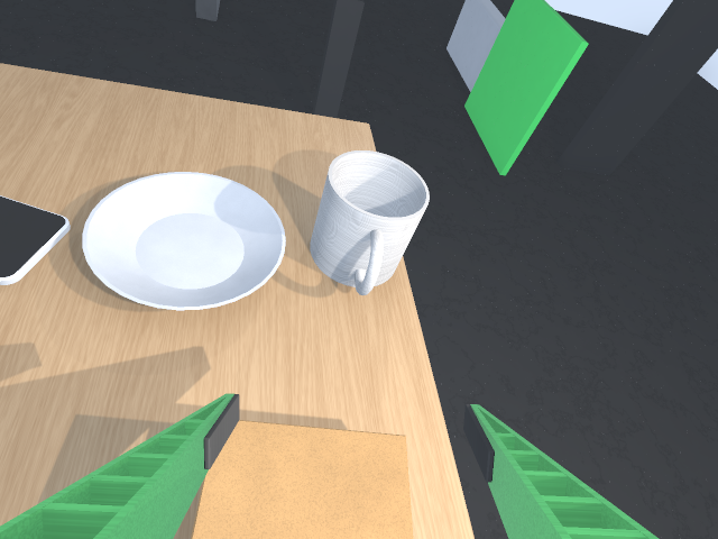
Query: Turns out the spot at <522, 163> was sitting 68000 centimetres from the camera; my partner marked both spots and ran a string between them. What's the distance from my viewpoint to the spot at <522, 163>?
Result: I think there's been a mix-up: it looks like 233.6 centimetres, not 68000 centimetres.
